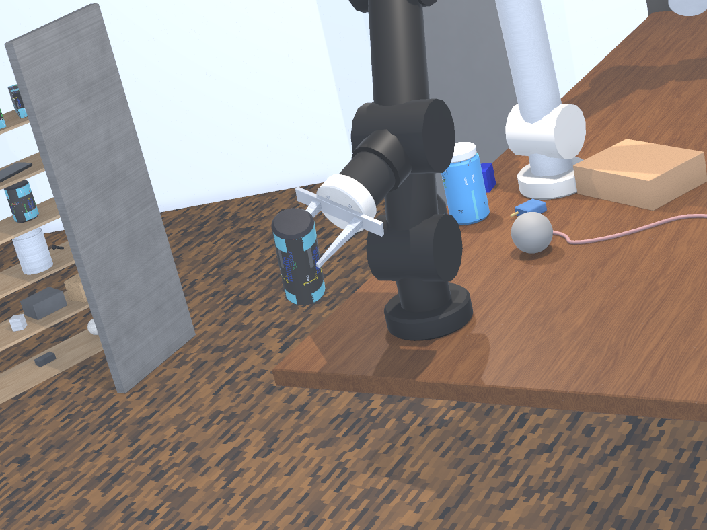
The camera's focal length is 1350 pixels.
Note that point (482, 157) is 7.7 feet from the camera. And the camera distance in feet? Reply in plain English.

The depth is 7.7 feet.

